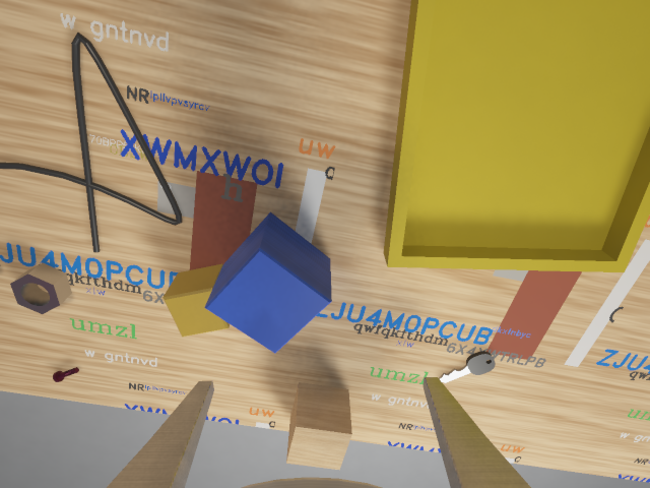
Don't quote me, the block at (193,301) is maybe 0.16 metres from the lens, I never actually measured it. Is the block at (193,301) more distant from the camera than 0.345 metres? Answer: No.
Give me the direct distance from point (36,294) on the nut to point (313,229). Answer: A straight line from point (36,294) on the nut to point (313,229) would be 0.18 metres long.
